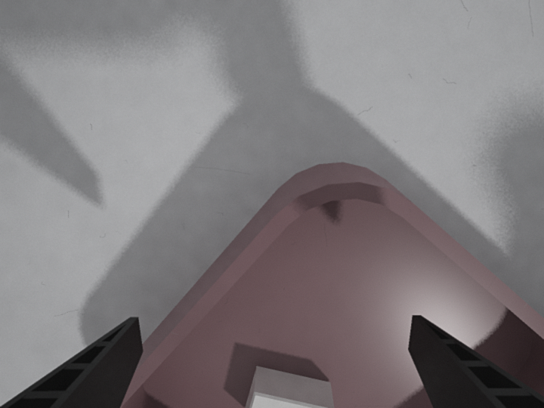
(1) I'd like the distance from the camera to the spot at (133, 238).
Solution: Around 5.9 inches
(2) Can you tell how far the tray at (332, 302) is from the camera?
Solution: Around 6 inches
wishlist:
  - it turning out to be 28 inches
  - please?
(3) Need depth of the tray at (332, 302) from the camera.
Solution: Around 6 inches
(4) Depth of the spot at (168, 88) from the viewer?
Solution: Around 5.1 inches
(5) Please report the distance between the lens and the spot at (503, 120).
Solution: Around 5 inches
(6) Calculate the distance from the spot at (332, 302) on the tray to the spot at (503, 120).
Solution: Around 3.9 inches
